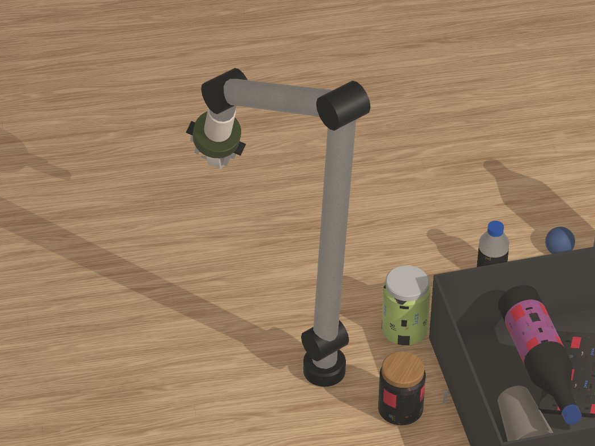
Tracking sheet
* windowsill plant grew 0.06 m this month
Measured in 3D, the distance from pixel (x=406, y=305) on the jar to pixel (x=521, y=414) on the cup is 0.3 m.
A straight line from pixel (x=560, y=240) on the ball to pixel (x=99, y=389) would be 0.92 m long.
